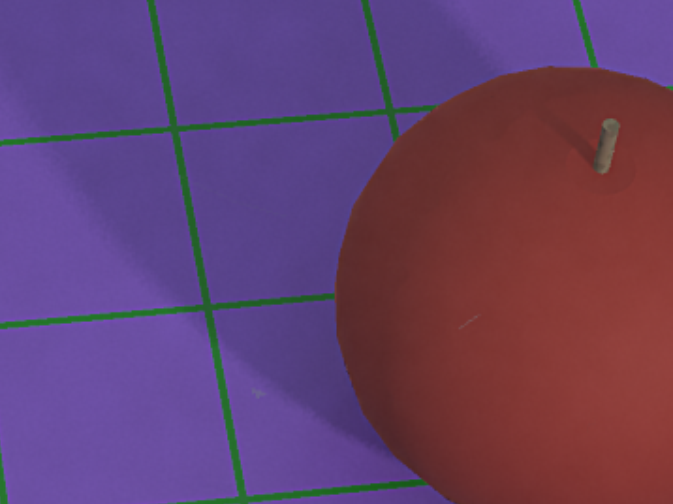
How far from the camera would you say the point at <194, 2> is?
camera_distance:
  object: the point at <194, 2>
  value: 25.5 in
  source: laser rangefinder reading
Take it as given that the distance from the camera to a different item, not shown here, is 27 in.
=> 25.5 in.
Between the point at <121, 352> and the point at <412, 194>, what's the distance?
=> 2.9 in.
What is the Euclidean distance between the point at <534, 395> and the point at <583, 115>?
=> 1.8 in.
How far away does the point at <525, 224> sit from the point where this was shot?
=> 21.3 in.
